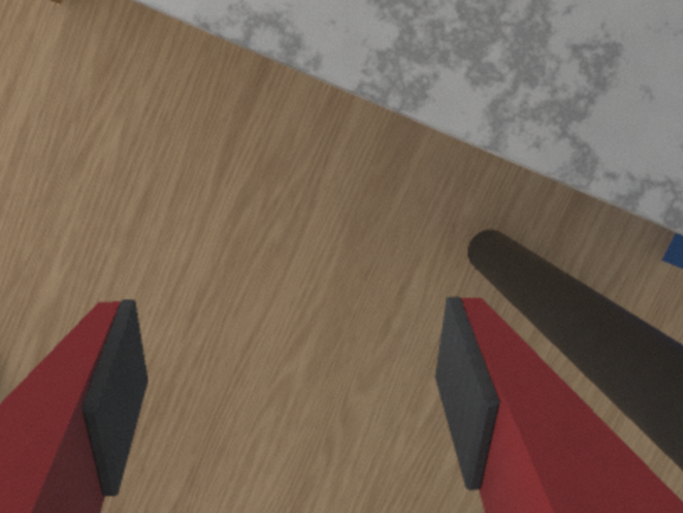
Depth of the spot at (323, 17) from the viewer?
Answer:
337 mm.
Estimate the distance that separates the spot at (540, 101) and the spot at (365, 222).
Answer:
941 mm.
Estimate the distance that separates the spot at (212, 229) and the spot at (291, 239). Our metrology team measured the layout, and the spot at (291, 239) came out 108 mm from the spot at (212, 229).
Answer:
108 mm.
